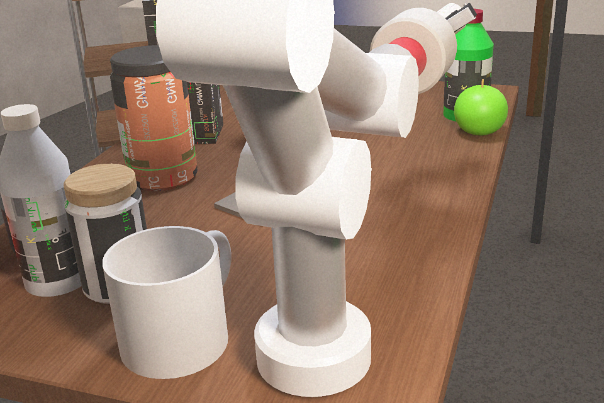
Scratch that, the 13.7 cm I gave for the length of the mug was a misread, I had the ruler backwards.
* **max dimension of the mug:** 12.2 cm.
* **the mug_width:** 8.5 cm.
